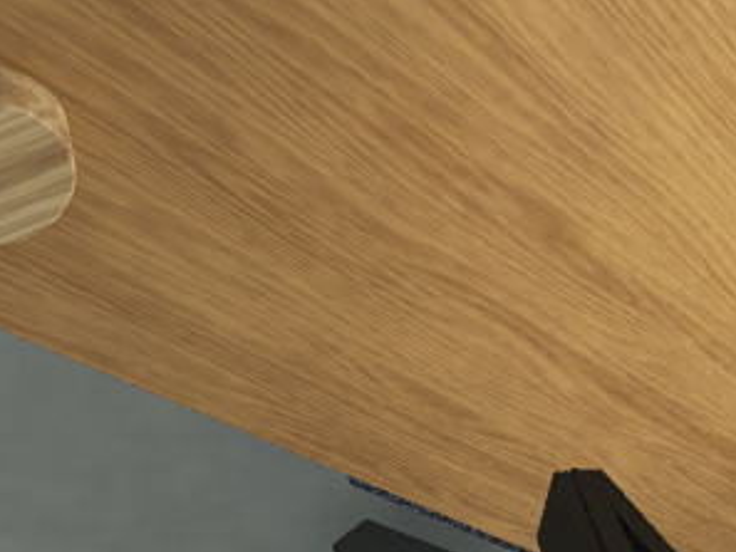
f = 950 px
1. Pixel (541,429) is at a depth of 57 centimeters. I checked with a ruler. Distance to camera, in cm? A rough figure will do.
That's 57 centimeters.
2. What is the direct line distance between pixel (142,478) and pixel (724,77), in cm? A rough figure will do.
I get 171 centimeters.
